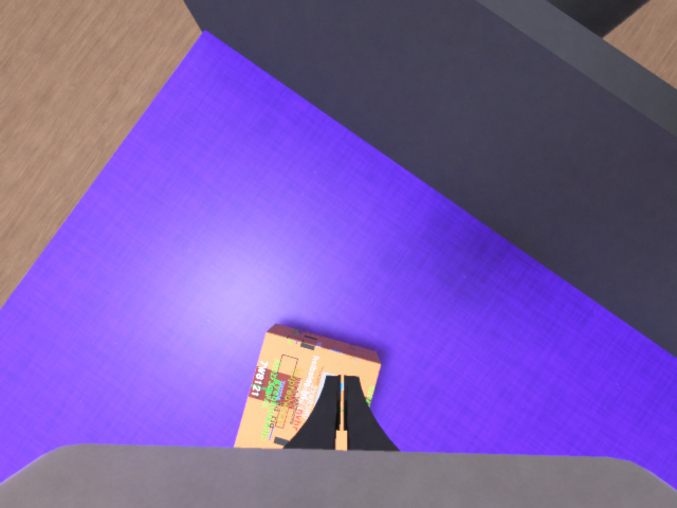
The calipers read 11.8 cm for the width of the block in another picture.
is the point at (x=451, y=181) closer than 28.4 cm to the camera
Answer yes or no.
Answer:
No
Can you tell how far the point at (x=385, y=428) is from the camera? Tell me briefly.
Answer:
Approximately 41.1 cm.
